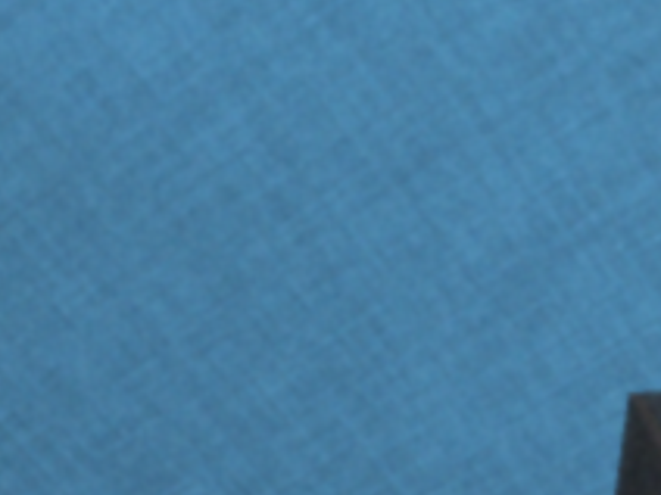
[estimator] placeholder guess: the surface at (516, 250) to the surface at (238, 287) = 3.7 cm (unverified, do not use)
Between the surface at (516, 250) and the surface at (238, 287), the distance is 4.9 cm.
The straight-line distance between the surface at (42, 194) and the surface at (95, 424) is 4.7 cm.
